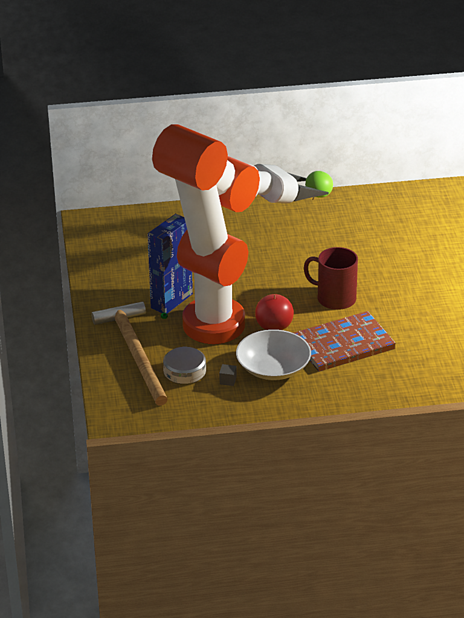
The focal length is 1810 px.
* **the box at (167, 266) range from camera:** 3.72 m.
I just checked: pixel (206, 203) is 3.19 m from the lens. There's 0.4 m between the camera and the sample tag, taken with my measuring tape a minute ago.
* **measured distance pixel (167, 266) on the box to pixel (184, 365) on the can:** 0.22 m.
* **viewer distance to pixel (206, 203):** 3.19 m.
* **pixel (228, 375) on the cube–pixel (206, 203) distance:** 0.32 m.
